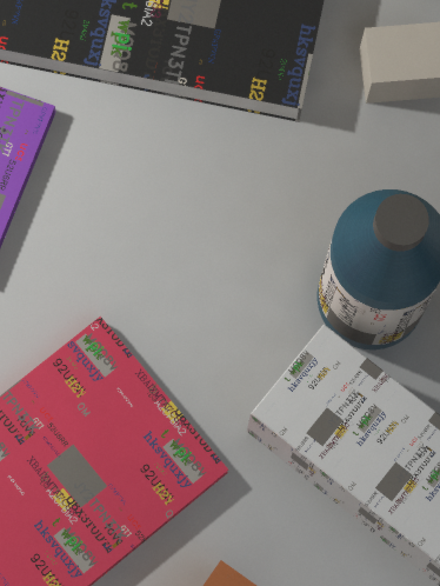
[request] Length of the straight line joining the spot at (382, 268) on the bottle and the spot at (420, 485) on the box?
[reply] approx. 14.3cm
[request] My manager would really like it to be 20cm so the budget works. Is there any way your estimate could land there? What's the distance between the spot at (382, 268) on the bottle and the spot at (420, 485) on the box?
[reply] approx. 14.3cm
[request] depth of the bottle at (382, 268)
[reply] approx. 115.5cm
